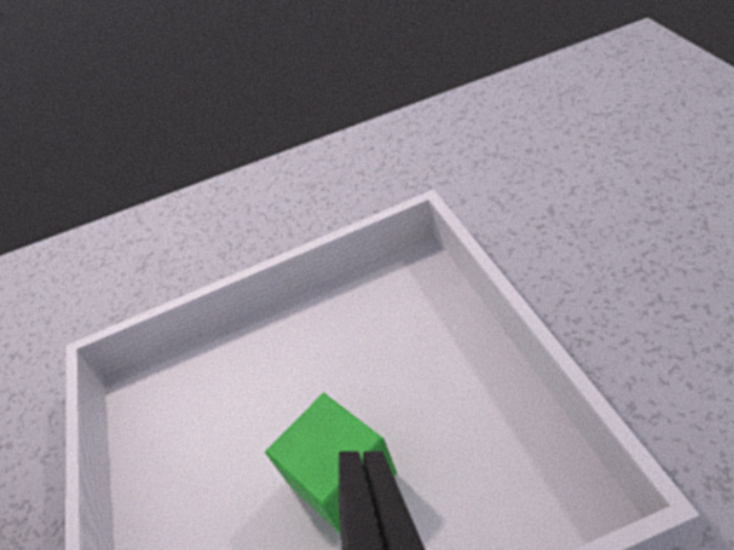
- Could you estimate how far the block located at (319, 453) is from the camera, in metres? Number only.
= 0.246
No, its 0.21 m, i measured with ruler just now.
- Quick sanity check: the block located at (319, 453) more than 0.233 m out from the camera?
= No
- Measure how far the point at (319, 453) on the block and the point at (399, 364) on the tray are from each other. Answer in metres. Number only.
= 0.072
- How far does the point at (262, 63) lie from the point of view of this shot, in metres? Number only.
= 1.899
